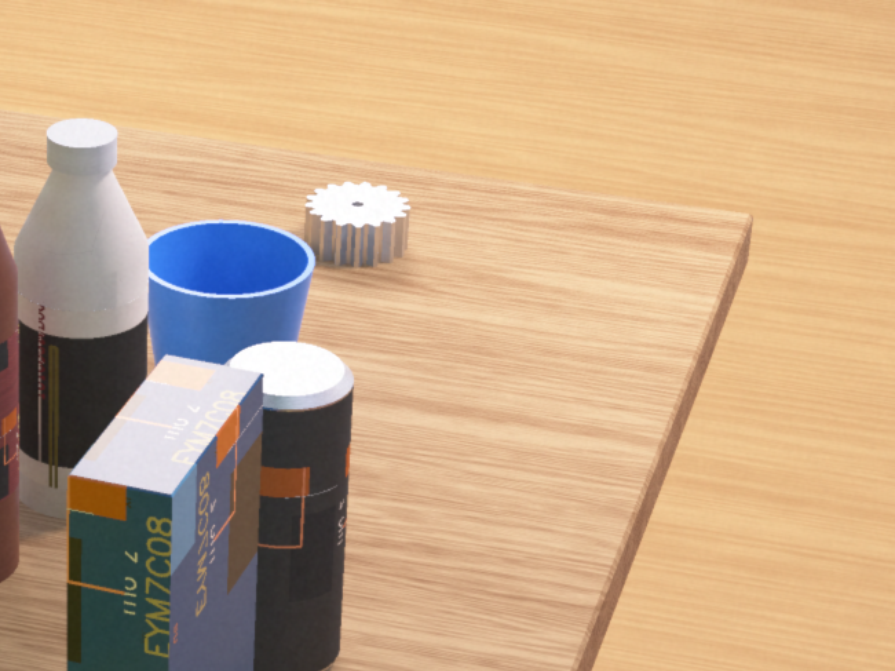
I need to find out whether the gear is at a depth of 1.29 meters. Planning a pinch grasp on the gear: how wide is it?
0.05 meters.
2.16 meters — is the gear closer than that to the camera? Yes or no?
Yes.
